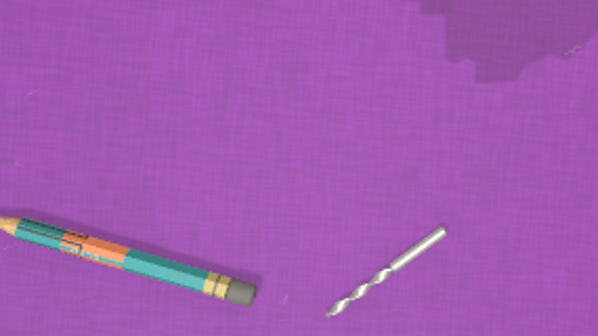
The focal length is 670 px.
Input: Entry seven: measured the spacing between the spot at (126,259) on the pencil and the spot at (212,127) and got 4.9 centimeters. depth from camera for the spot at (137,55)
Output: That's 22.3 centimeters.
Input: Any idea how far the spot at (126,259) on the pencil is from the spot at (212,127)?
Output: 4.9 centimeters
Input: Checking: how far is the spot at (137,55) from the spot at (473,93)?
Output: Straight line: 10.9 centimeters.
